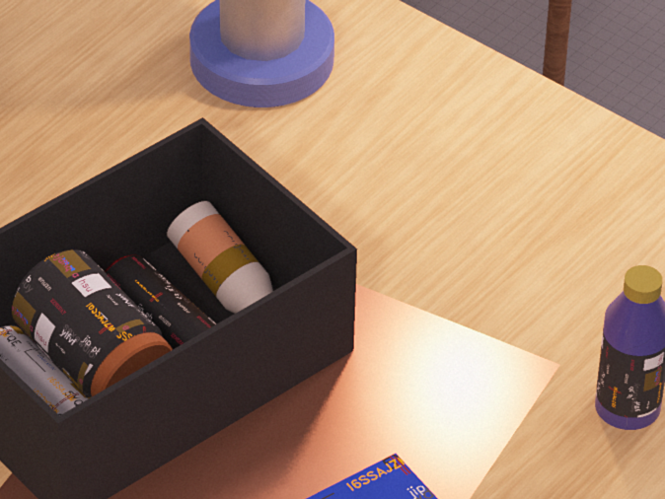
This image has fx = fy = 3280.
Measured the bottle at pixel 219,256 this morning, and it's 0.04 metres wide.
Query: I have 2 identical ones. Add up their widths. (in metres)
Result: 0.08 metres.
